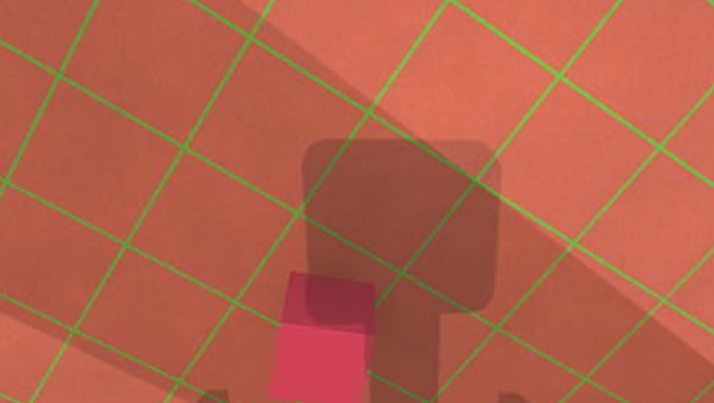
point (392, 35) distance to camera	120 mm.
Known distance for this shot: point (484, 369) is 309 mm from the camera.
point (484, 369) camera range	309 mm.
